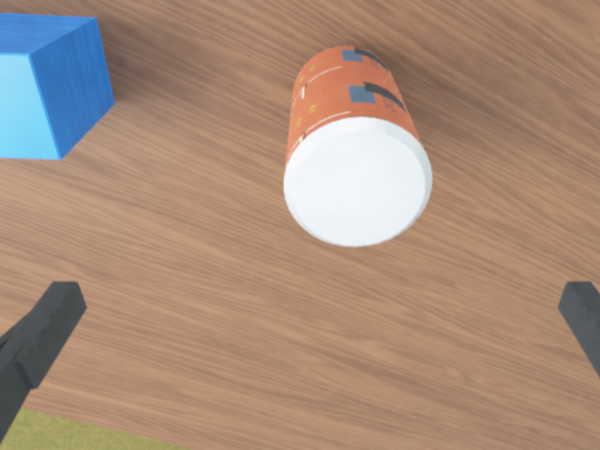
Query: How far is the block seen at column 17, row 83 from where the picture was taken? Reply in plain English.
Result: I'd say 227 millimetres.
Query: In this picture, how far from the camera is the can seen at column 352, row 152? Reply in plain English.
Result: Depth: 196 millimetres.
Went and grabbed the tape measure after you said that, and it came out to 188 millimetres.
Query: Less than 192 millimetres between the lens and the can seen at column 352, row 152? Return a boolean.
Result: True
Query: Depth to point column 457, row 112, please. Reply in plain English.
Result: The camera is 298 millimetres from point column 457, row 112.
